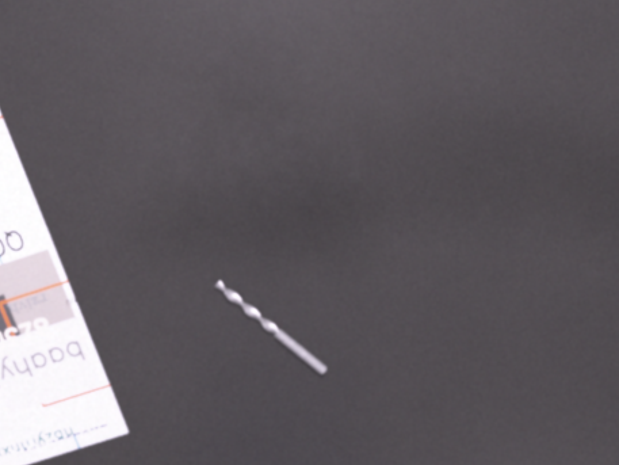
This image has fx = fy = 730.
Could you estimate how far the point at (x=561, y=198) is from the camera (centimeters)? 24.8 centimetres
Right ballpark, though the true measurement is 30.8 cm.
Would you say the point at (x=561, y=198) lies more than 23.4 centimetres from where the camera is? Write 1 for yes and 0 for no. 1
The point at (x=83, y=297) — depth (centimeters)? 30 centimetres
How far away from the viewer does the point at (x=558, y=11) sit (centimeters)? 29.2 centimetres
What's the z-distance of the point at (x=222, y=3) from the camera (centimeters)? 28.1 centimetres
